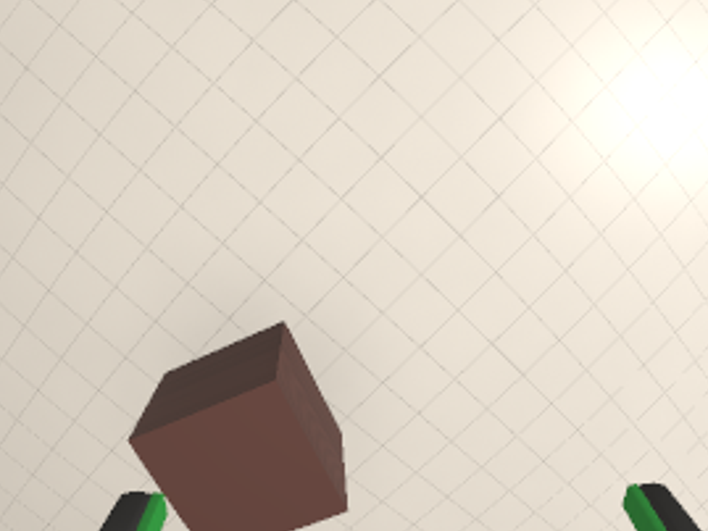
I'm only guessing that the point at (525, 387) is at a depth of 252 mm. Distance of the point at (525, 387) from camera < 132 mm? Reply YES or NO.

NO

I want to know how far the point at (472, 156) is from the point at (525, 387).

About 79 mm apart.

